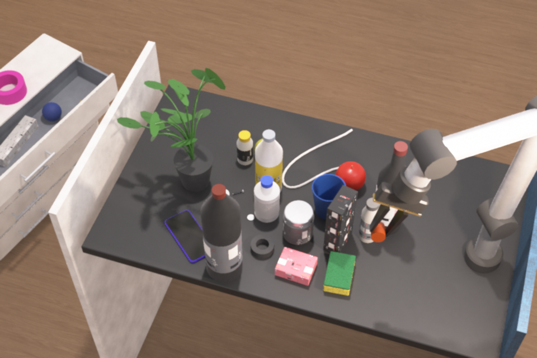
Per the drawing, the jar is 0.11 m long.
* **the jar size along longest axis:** 0.11 m
